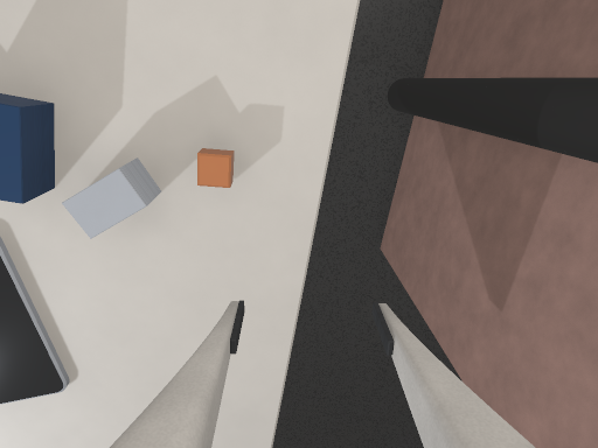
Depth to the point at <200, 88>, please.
Approx. 0.29 meters
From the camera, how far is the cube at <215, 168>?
Approx. 0.286 meters
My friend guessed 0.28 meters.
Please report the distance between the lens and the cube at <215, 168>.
Approx. 0.286 meters
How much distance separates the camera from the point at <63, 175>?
Approx. 0.305 meters
